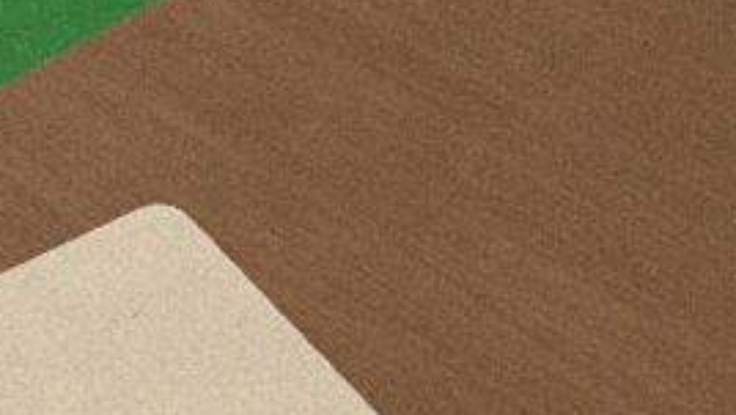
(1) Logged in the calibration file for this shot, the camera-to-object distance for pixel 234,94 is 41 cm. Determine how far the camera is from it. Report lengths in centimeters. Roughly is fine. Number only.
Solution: 41
